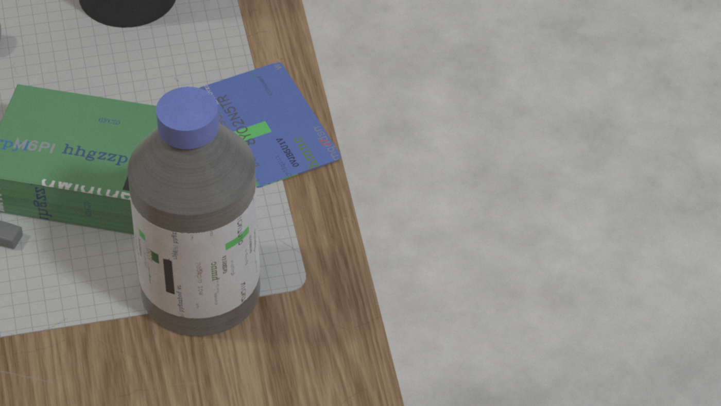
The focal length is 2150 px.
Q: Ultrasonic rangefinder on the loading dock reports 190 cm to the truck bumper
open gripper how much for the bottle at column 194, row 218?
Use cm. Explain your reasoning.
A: Distance ≈ 108.2 cm
Edges: (132, 217), (256, 205)
Apparent size = √((256 − 132)² + (217 − 205)²) = 125 px
Real size = distance × apparent size ÷ focal length = 108.2 × 125 ÷ 2150 = 6.3 cm
